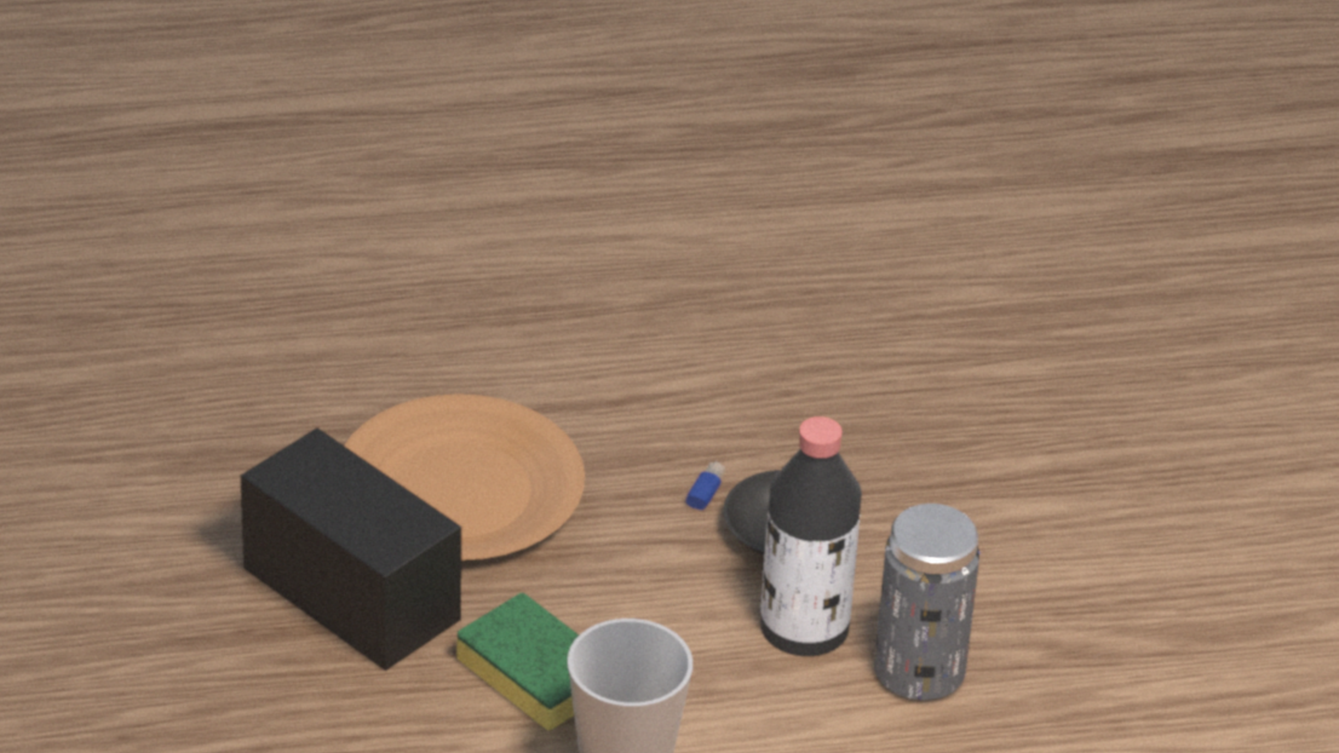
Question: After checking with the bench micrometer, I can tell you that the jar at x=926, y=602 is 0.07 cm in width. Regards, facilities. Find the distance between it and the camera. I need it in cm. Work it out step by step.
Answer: 0.07 cm can't be right, so I'll go by the picture.
Actual span ~ 6.7 cm
Edges: (880, 596), (973, 606)
Span in the image = sqrt((973 - 880)**2 + (606 - 596)**2) = 94 px
Focal length ~ 4050 px
Distance from the camera = focal length * actual span / span in the image = 4050 * 6.7 / 94 = 288.7 cm
